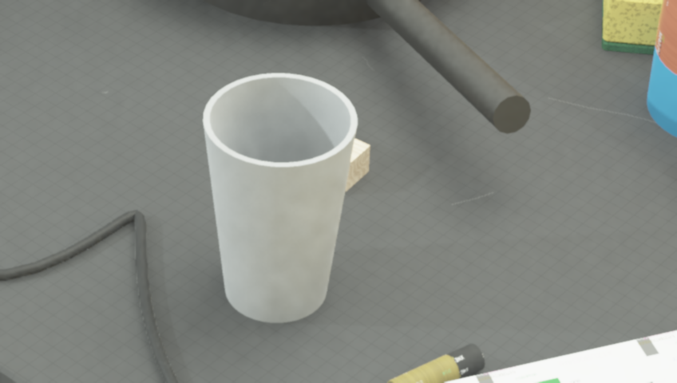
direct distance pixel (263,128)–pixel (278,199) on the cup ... 66 mm
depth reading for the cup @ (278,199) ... 1066 mm
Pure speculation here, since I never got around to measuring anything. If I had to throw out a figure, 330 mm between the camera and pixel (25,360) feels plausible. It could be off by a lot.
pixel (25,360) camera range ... 1101 mm
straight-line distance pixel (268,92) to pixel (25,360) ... 179 mm
